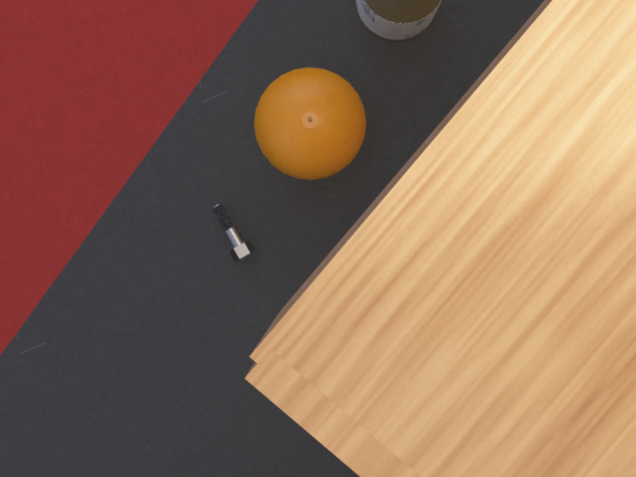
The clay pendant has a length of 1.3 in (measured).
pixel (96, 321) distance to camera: 43 in
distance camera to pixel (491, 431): 24 in
